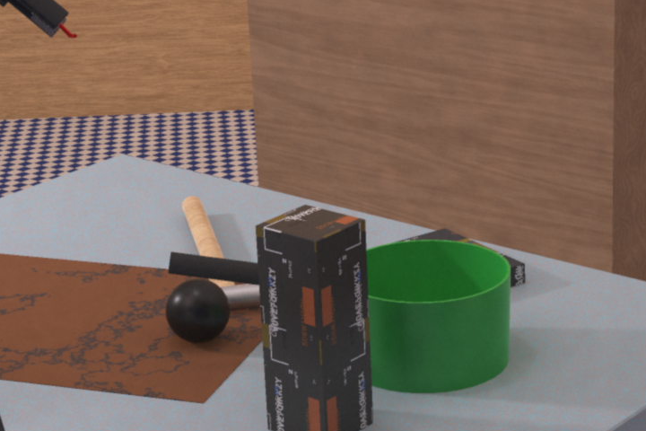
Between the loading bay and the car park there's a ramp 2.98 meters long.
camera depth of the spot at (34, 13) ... 1.7 meters.
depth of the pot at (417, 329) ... 1.78 meters.
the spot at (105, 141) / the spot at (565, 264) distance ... 3.3 meters.
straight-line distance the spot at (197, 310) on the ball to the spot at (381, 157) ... 1.41 meters.
